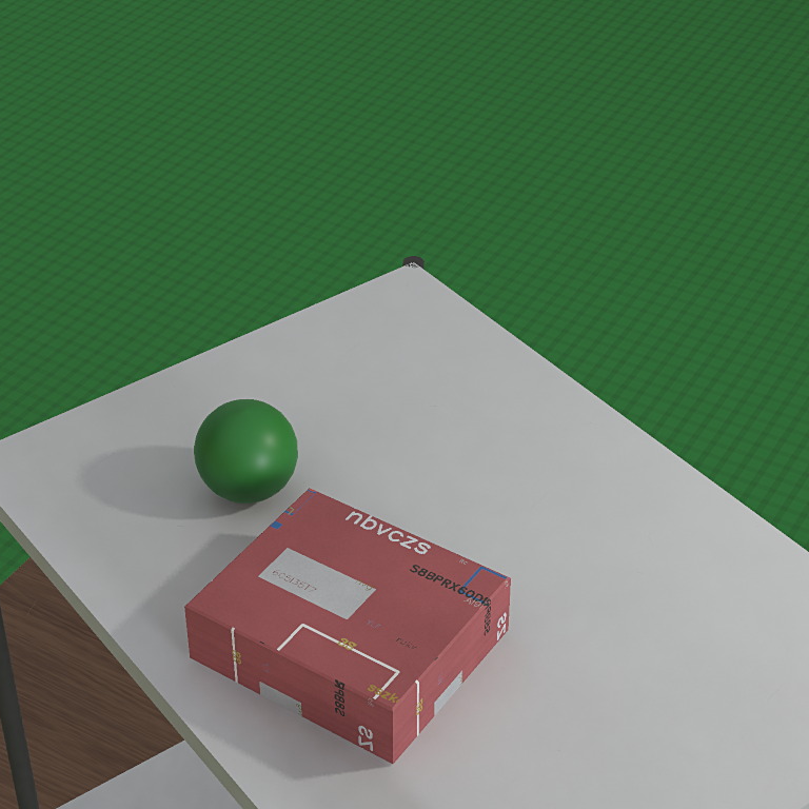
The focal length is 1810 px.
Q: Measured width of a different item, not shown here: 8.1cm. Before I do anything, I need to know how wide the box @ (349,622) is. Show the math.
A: Depth: about 62.5 cm
Endpoints: (236, 558), (465, 678)
Size in pixels = sqrt((465 - 236)^2 + (678 - 558)^2) = 259 px
True size = depth * size in pixels / focal length = 62.5 * 259 / 1810 = 8.9 cm
